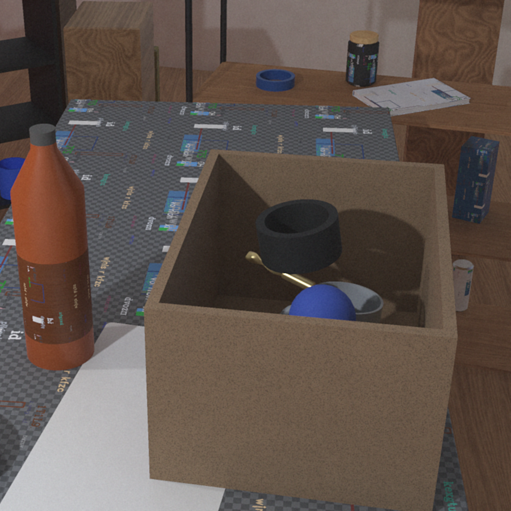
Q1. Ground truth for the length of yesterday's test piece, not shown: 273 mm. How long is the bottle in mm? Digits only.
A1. 316

